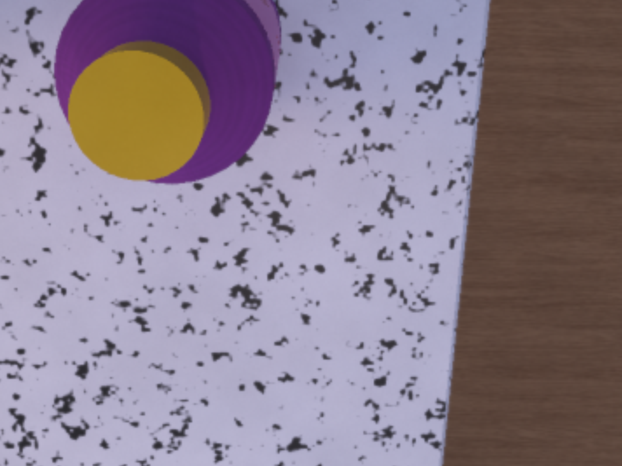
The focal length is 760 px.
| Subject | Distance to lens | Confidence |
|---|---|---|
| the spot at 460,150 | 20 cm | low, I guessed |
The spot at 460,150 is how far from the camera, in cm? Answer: 30.1 cm
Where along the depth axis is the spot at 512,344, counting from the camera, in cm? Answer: 124.8 cm
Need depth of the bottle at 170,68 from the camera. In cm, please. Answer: 16.5 cm
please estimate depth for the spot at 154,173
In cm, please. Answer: 17.4 cm
